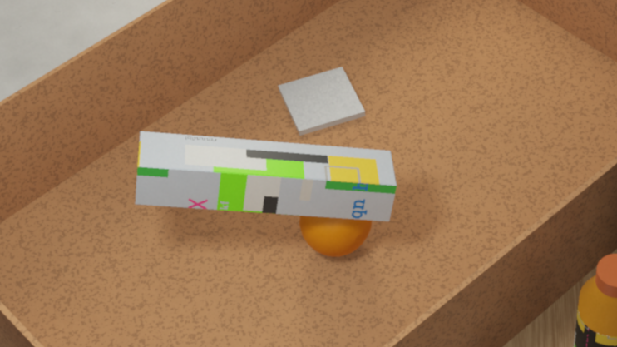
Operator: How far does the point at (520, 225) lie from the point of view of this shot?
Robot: 1114 millimeters
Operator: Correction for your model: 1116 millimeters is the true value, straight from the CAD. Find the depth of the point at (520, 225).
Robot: 1116 millimeters
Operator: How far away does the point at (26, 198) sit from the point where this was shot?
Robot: 1176 millimeters
